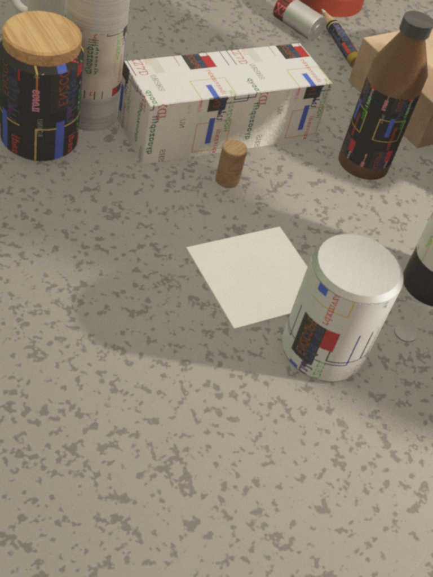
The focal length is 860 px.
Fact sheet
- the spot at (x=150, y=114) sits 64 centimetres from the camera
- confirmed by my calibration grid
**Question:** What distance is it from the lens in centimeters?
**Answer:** 64

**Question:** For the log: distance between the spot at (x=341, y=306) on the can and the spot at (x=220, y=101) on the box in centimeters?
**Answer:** 22.8

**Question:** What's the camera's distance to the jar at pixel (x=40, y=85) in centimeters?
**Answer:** 60.1

